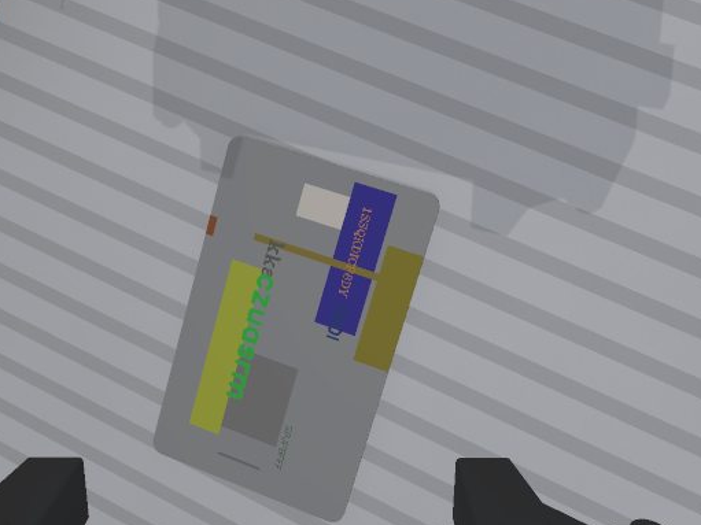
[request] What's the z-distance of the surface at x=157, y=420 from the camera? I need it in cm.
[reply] 18.5 centimetres
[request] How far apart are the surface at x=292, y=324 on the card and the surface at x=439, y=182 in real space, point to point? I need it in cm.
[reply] 5 centimetres
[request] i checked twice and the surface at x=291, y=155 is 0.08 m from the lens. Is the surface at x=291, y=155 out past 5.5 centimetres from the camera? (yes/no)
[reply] Yes
